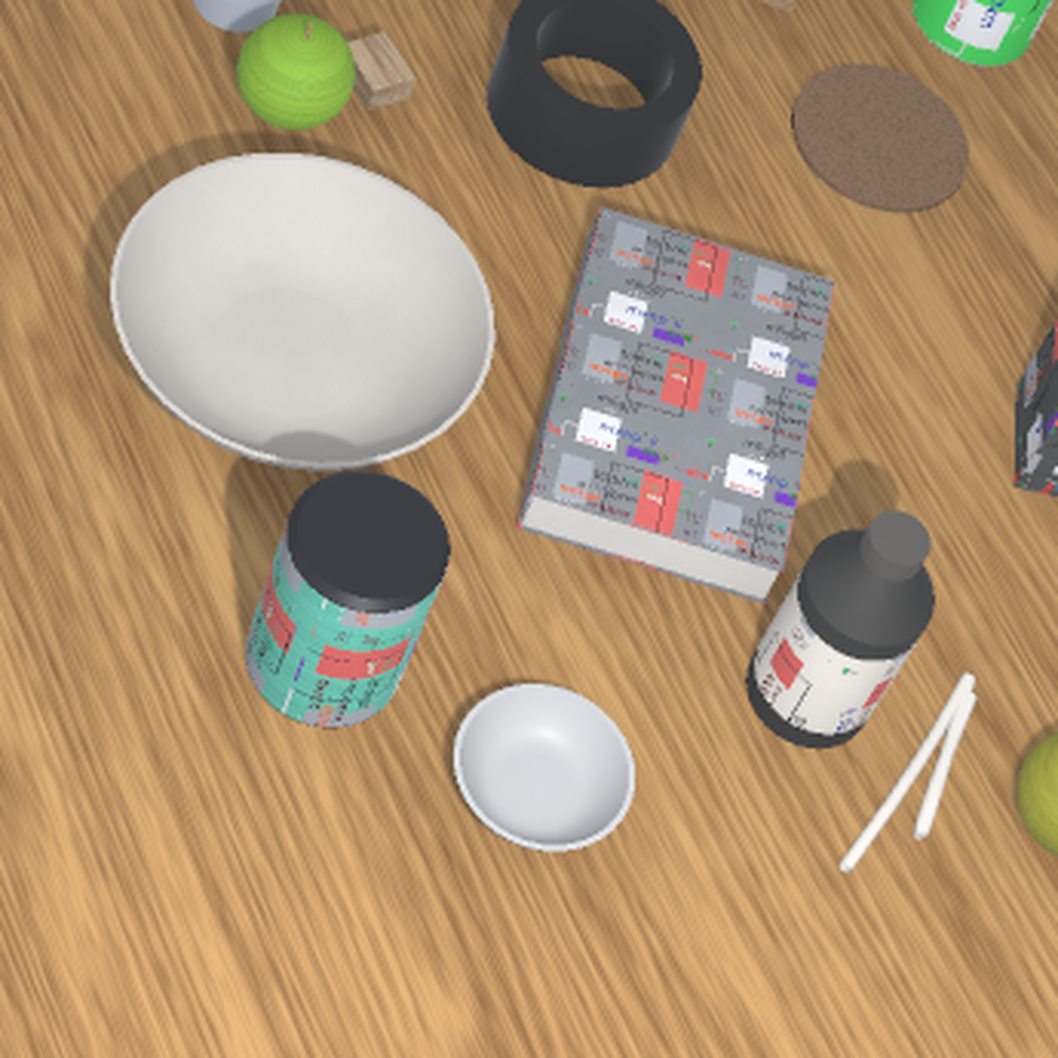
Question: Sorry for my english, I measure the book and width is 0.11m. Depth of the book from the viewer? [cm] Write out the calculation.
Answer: True size = 11.0 cm (your figure)
Endpoints: (553, 373), (806, 436)
Apparent size = √((806 - 553)² + (436 - 373)²) = 261 px
Focal length ≈ 3330 px
Depth = focal length · true size / apparent size = 3330 · 11.0 / 261 = 140.3 cm
